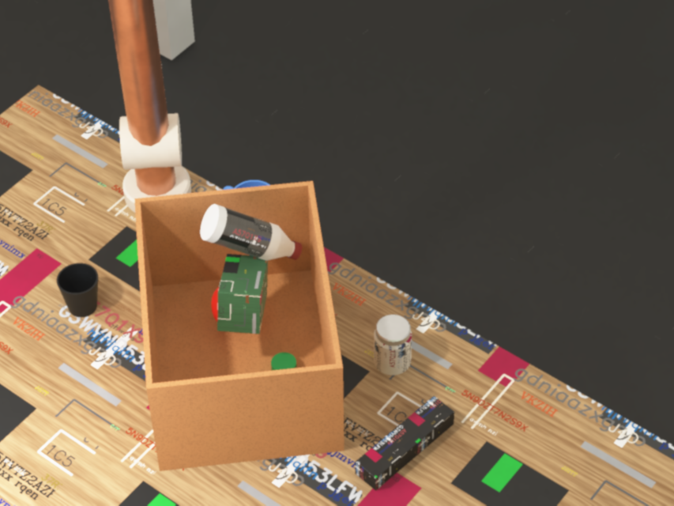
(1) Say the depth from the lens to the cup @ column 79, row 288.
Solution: 2.95m.
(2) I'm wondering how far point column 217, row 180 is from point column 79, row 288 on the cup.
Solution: 1.27m.
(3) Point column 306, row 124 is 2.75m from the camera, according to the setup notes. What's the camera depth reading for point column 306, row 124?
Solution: 2.75m.
